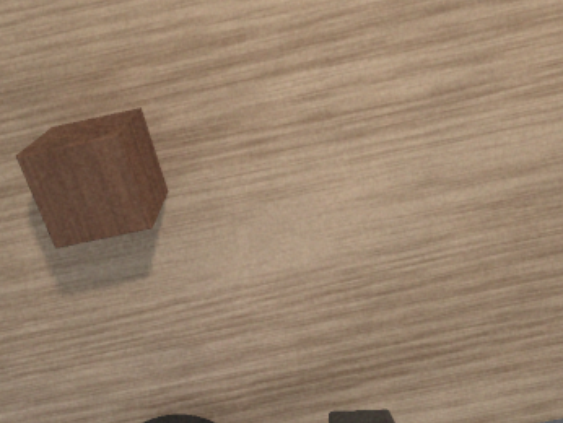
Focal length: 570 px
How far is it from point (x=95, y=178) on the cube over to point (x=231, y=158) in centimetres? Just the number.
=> 8.2
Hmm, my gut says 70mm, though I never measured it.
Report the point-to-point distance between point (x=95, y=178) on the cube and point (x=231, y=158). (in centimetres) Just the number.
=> 8.2
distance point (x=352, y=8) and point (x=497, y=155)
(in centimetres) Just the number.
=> 12.2
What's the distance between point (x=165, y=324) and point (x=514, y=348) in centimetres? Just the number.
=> 23.9
